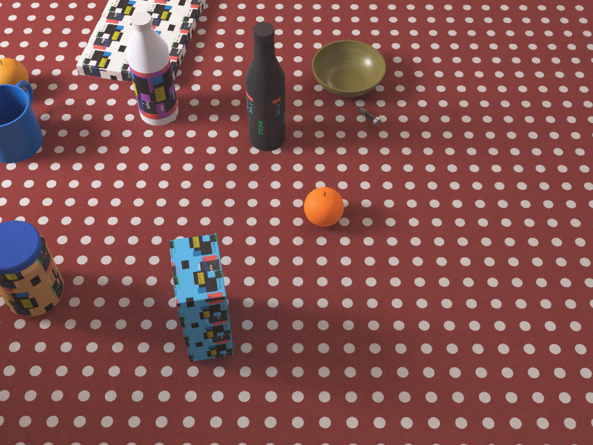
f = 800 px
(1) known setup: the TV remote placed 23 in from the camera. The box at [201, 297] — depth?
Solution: 37.6 in
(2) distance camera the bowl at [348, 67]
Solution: 55.2 in
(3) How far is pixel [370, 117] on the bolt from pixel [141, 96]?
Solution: 14.8 in
